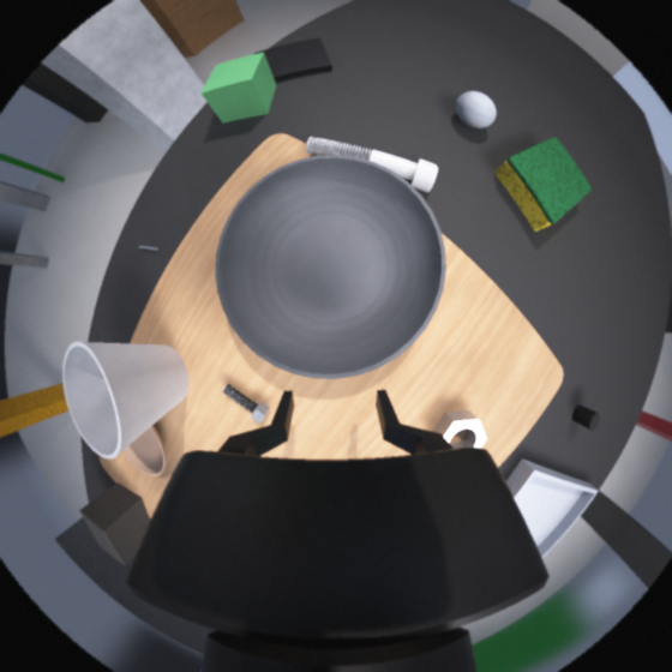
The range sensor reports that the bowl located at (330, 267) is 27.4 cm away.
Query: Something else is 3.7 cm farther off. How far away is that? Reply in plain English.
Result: It works out to 31.1 cm.
